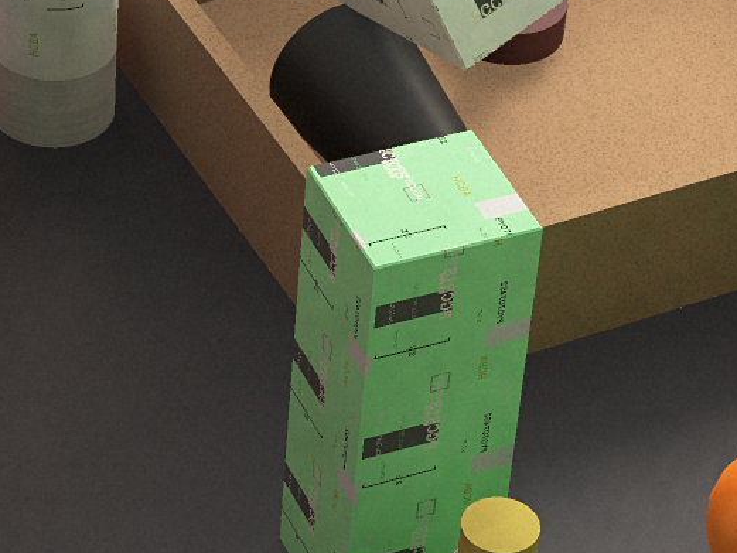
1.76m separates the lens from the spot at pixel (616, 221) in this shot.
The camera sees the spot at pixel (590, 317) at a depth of 1.8m.
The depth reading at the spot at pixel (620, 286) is 1.79m.
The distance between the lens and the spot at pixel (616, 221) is 1.76m.
